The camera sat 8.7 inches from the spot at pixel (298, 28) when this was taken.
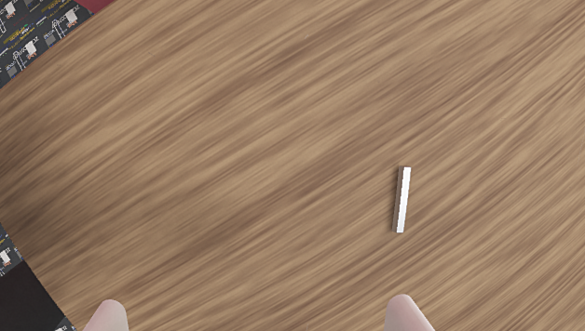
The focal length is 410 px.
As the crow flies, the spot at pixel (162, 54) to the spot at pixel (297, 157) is 3.8 inches.
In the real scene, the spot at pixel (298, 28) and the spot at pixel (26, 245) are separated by 8.4 inches, point to point.
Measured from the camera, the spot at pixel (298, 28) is 8.7 inches away.
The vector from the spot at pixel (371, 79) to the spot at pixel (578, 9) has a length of 7.3 inches.
